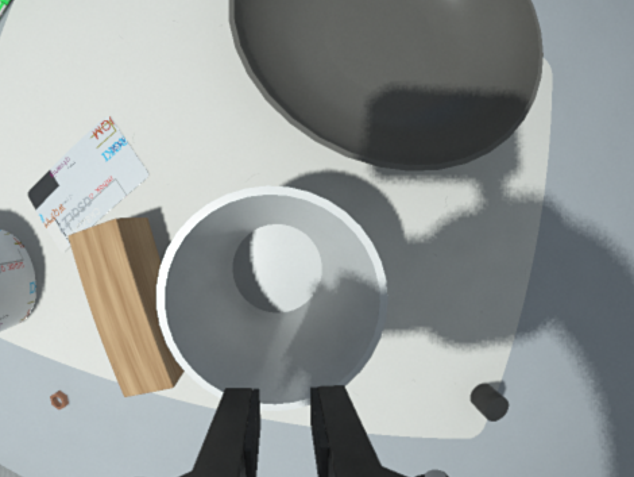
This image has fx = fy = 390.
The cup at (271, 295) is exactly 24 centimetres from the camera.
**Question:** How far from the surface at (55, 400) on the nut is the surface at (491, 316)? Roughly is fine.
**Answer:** 33 centimetres

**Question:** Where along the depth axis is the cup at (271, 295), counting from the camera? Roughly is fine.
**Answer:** 24 centimetres

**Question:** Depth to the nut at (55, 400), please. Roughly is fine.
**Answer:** 24 centimetres

